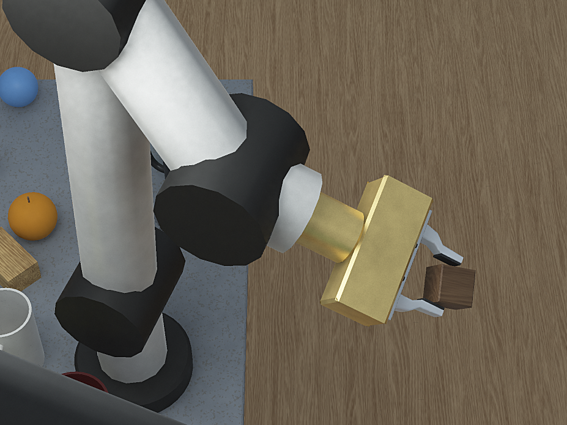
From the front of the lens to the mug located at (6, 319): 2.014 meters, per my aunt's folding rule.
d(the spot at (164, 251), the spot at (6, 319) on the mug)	0.333 meters
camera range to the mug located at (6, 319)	2.014 meters
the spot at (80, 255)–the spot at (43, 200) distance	0.416 meters
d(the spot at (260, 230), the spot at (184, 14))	2.647 meters
